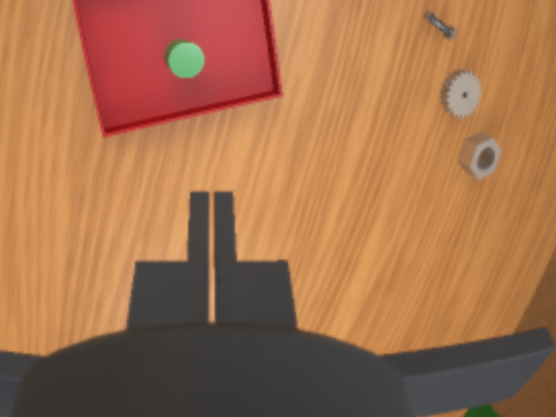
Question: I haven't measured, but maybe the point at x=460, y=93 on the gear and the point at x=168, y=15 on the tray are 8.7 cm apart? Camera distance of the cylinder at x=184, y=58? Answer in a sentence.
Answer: I'd estimate 31.5 cm.

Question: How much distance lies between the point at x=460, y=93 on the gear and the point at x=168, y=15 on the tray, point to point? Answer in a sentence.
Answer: That's roughly 27.4 cm.

